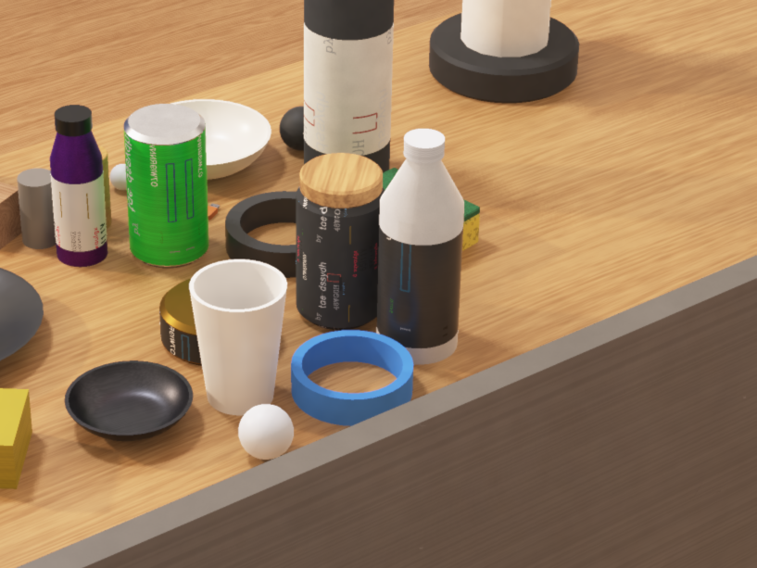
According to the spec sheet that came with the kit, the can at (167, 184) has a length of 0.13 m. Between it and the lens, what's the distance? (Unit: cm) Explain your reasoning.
True size ≈ 13.0 cm, as given
Edge pixels: (163, 104), (170, 266)
Apparent size = √((170 − 163)² + (266 − 104)²) = 162 px
Focal length ≈ 2110 px
Distance = focal length × true size / apparent size = 2110 × 13.0 / 162 = 169.3 cm
